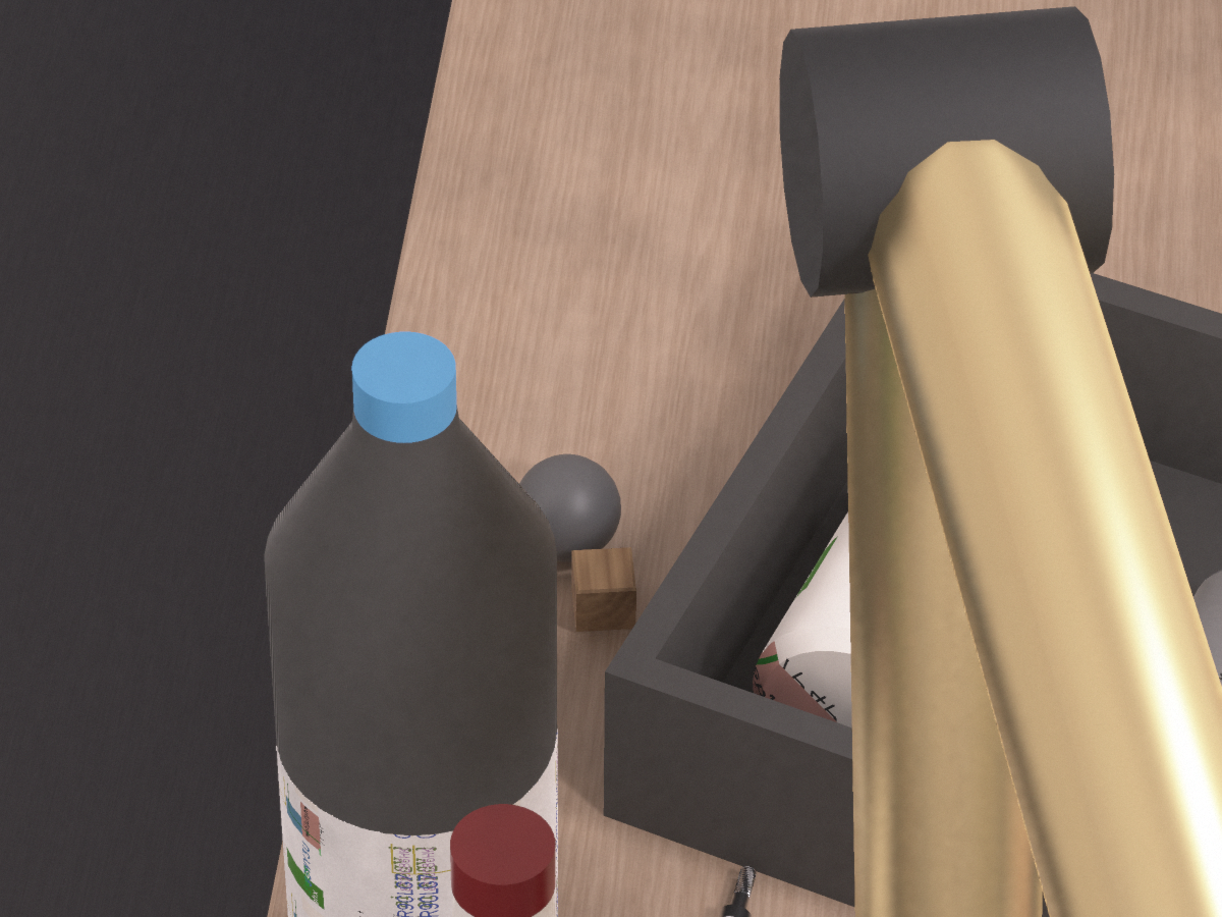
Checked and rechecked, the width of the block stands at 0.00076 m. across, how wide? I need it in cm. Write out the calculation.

0.00076 m can't be right, so I'll go by the picture.
Depth: about 164.8 cm
Endpoints: (572, 591), (635, 587)
Size in the image = sqrt((635 - 572)^2 + (591 - 587)^2) = 63 px
Focal length: about 4550 px
Real size = depth * size in the image / focal length = 164.8 * 63 / 4550 = 2.3 cm
